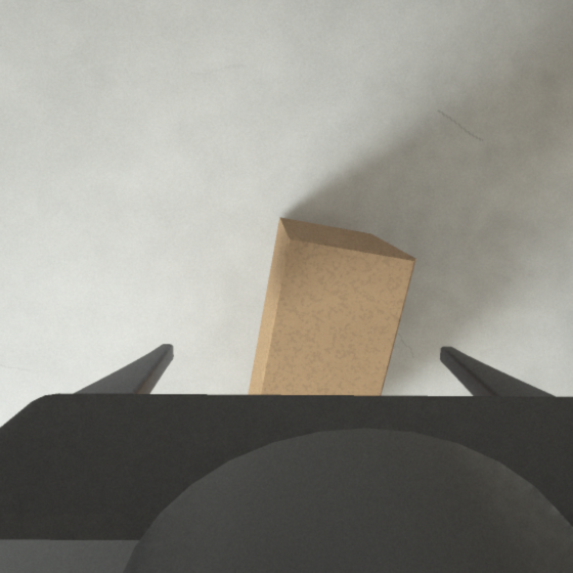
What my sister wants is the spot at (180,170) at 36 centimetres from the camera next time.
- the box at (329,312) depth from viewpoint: 14 centimetres.
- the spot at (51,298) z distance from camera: 20 centimetres.
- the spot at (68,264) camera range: 20 centimetres.
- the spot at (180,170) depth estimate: 19 centimetres.
